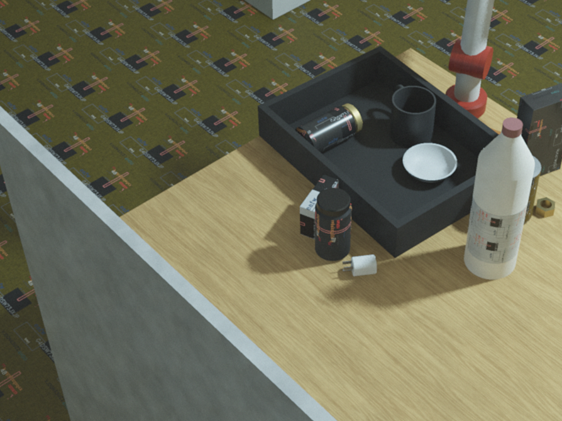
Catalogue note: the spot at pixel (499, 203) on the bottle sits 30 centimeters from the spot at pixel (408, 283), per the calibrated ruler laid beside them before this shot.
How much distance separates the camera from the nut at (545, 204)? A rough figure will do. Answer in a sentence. The camera is 265 centimeters from the nut at (545, 204).
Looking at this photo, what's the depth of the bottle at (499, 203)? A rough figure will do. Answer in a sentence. The depth is 233 centimeters.
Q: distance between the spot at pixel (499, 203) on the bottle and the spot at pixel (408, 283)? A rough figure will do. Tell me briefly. Straight line: 30 centimeters.
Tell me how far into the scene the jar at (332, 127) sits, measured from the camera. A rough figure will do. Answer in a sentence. The depth is 275 centimeters.
